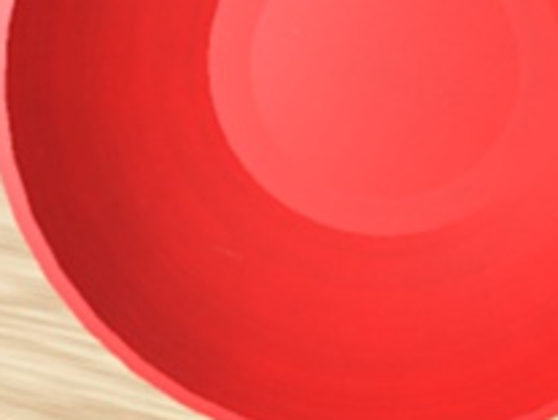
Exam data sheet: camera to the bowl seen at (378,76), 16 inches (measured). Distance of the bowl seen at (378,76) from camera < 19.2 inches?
Yes
